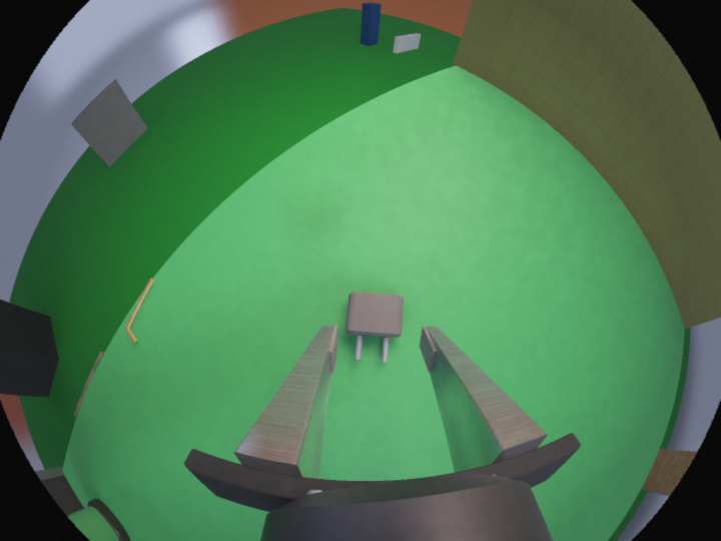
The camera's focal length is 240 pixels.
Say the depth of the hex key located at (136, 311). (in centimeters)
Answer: The camera is 16.3 centimetres from the hex key located at (136, 311).
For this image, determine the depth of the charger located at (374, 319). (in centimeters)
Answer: Looks like 16.1 centimetres.
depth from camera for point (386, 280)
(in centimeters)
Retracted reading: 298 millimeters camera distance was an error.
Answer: Close to 18.8 centimetres.
